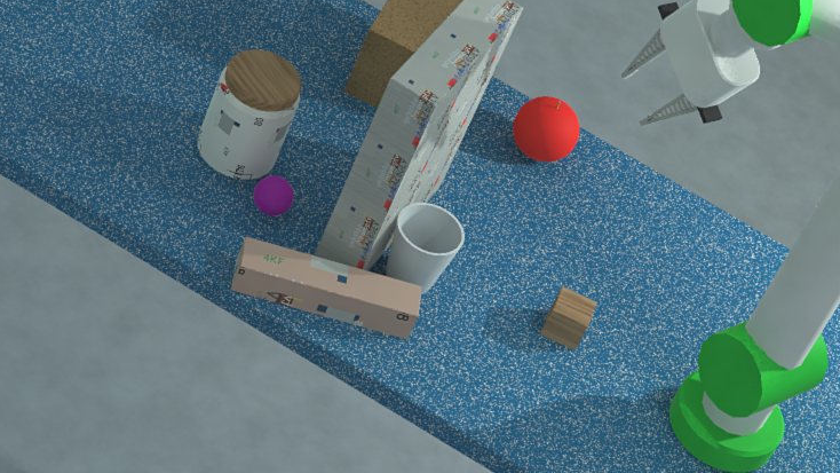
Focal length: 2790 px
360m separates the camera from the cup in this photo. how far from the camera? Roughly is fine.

That 360m doesn't fit this picture. I'd estimate 3m.

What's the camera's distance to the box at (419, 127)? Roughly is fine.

Close to 2.8m.

